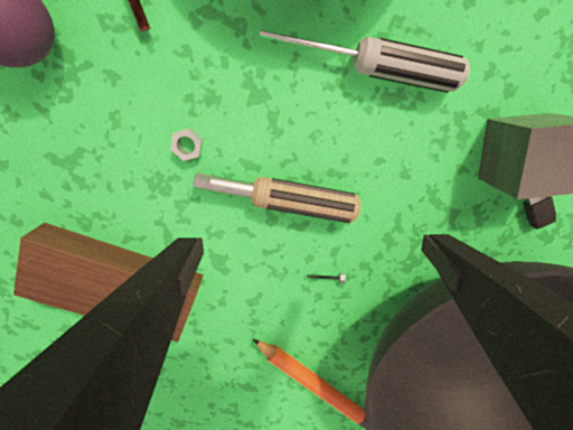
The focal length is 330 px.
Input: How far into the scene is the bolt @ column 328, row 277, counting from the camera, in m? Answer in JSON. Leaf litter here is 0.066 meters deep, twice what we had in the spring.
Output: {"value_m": 0.232}
